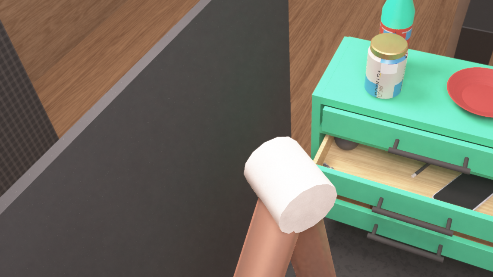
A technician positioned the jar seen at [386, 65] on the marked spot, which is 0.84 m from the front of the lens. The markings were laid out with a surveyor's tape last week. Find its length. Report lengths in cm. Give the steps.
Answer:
Distance ≈ 84.0 cm, as given
Endpoints: (379, 98), (391, 33)
Apparent size = sqrt((391 - 379)^2 + (98 - 33)^2) = 66 px
Focal length ≈ 500 px
True size = distance * apparent size / focal length = 84.0 * 66 / 500 = 11.1 cm
